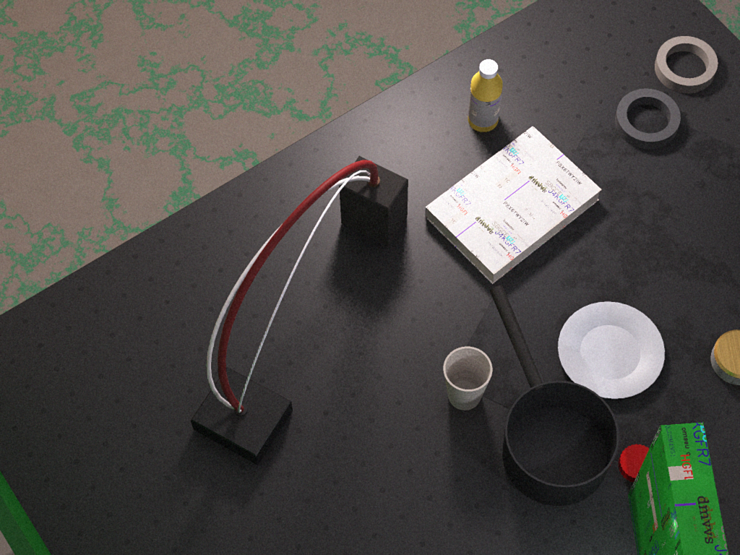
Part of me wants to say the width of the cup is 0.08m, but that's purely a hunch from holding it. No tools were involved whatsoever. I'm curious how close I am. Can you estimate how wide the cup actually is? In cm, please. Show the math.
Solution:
Depth: about 223.8 cm
Edge pixels: (445, 378), (489, 378)
Span in pixels = 489 - 445 = 44 px
Focal length: about 1440 px
Actual span = depth * span in pixels / focal length = 223.8 * 44 / 1440 = 6.8 cm
